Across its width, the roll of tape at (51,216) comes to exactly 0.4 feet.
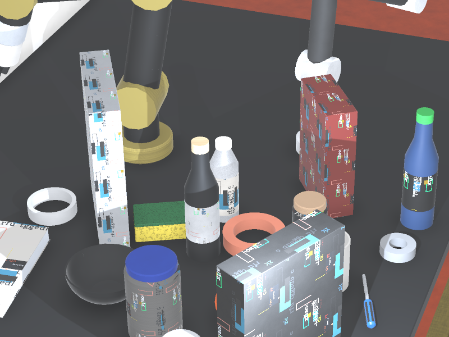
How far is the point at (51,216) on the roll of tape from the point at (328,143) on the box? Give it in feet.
2.3
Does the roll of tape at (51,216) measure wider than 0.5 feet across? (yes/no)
no
